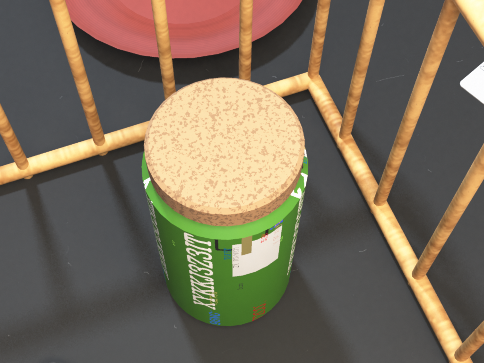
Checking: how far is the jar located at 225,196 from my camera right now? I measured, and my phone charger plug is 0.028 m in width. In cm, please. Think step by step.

Physical size: about 7.0 cm
Edges: (145, 192), (301, 210)
Size in pixels = sqrt((301 - 145)^2 + (210 - 192)^2) = 157 px
Focal length: about 740 px
Distance from the camera = focal length * physical size / size in pixels = 740 * 7.0 / 157 = 33.0 cm
